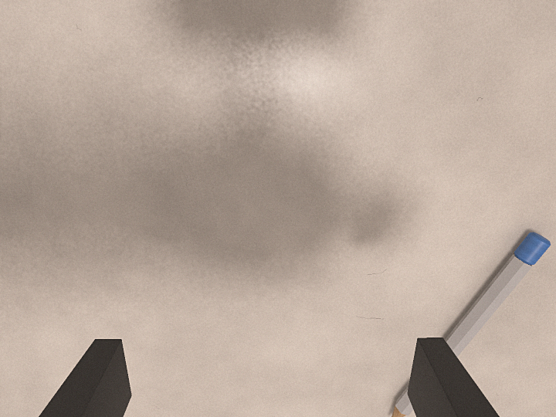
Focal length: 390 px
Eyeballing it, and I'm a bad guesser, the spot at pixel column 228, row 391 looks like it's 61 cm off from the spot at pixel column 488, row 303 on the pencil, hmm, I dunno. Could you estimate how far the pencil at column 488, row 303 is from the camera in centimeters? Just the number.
17
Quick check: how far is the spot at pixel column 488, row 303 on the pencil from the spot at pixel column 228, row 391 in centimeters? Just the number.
13
